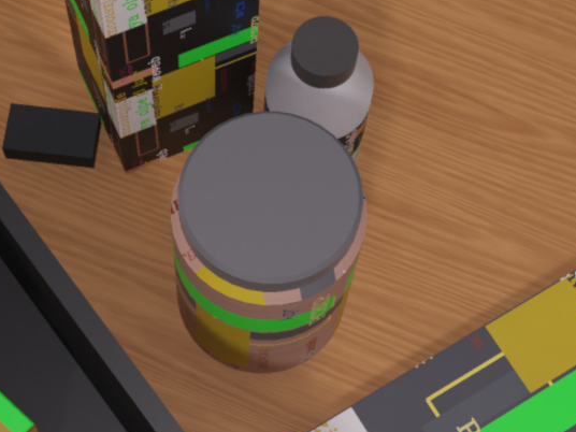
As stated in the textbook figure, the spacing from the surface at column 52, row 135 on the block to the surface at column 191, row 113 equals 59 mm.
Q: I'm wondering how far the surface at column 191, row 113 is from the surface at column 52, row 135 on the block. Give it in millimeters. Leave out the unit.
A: 59
